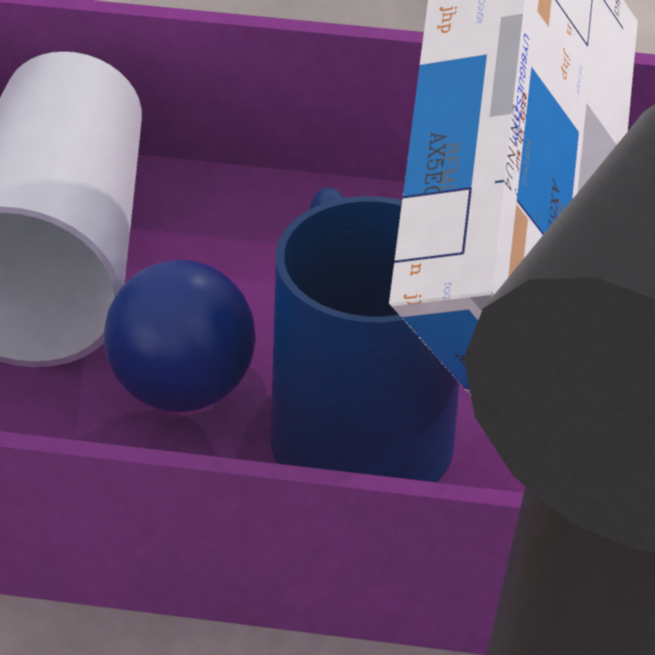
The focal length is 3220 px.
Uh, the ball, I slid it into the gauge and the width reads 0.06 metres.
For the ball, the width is 0.06 metres.
